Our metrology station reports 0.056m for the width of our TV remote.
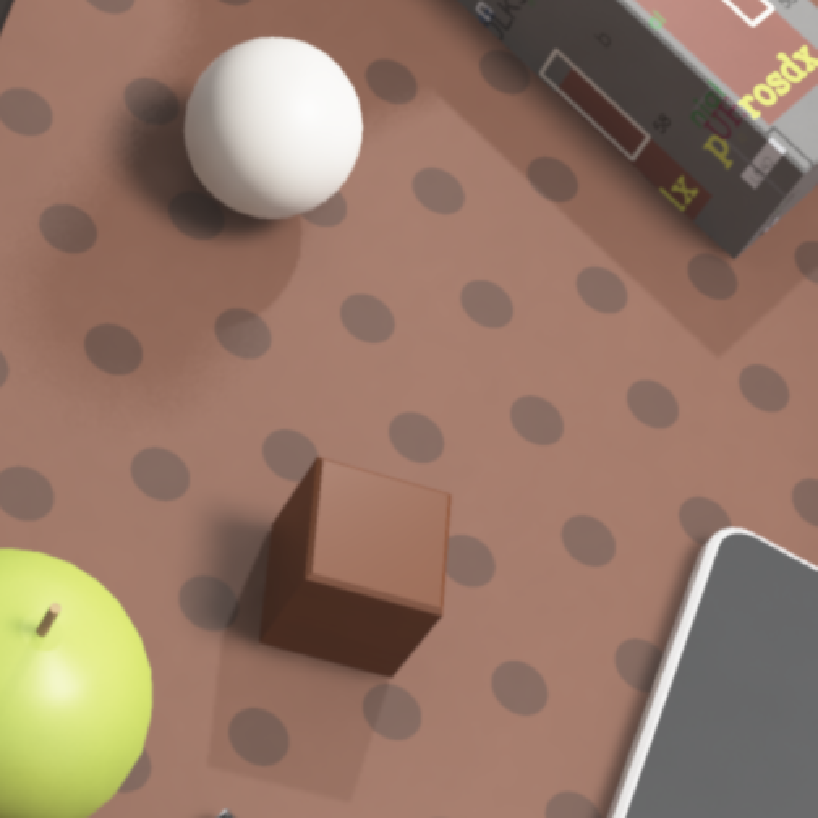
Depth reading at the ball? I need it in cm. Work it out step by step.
True size ≈ 4.2 cm
Opposite edges: (185, 127), (360, 127)
Size in pixels = 360 - 185 = 175 px
Focal length ≈ 2960 px
Distance from the camera = focal length * true size / size in pixels = 2960 * 4.2 / 175 = 71.0 cm
